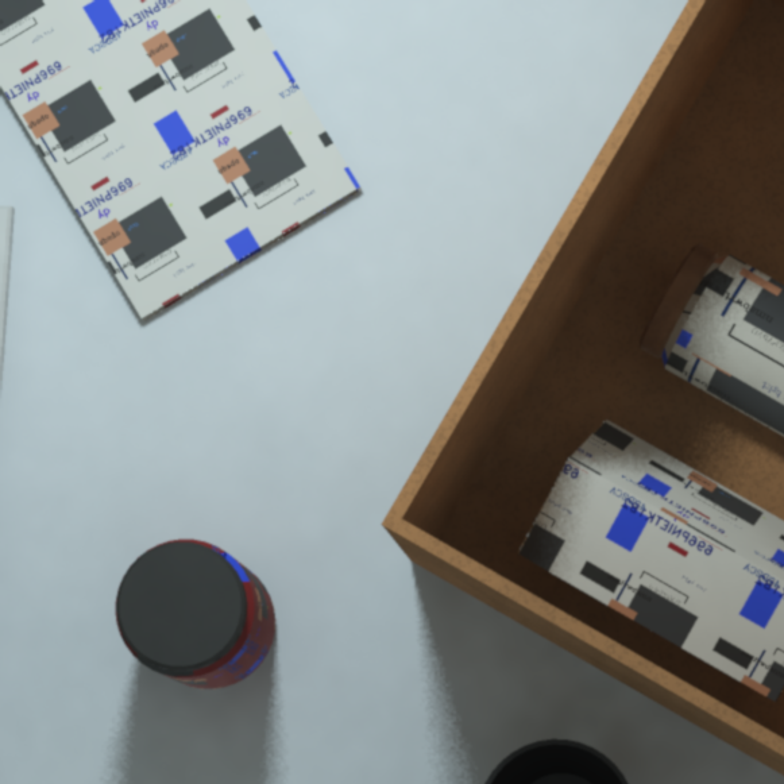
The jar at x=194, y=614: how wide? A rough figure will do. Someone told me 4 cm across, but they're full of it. approximately 8 cm
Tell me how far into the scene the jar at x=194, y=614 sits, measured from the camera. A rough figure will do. approximately 219 cm
